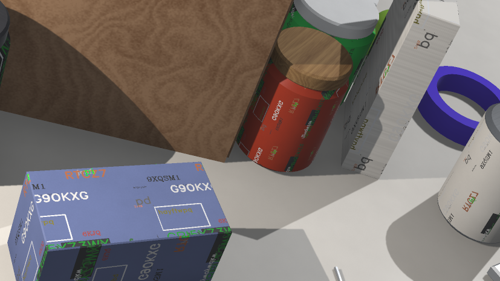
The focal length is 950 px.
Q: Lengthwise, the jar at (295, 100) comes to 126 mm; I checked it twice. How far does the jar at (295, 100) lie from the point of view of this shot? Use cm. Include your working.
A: Real size = 12.6 cm, as given
Edge pixels: (269, 168), (325, 33)
Size in pixels = sqrt((325 - 269)^2 + (168 - 33)^2) = 146 px
Depth = focal length * real size / size in pixels = 950 * 12.6 / 146 = 82.0 cm
